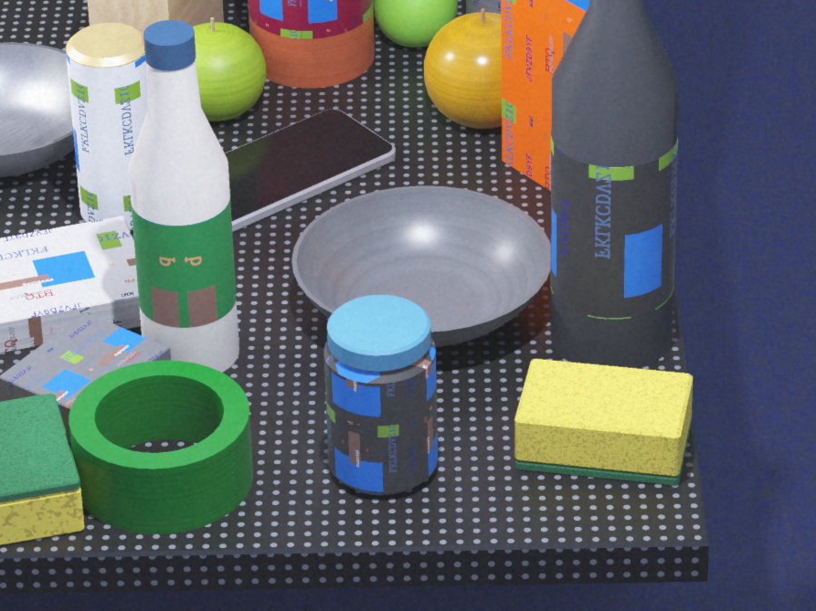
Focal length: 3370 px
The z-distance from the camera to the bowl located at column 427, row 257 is 2.18 metres.
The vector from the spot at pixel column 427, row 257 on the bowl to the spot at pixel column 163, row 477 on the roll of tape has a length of 0.31 metres.
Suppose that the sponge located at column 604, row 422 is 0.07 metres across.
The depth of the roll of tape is 1.96 metres.
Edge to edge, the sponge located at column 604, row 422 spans 0.07 metres.
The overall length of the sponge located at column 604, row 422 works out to 0.1 metres.
